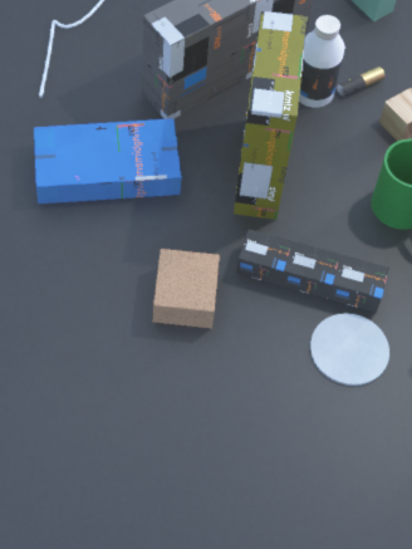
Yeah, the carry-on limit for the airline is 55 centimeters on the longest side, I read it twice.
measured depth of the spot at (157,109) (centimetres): 151
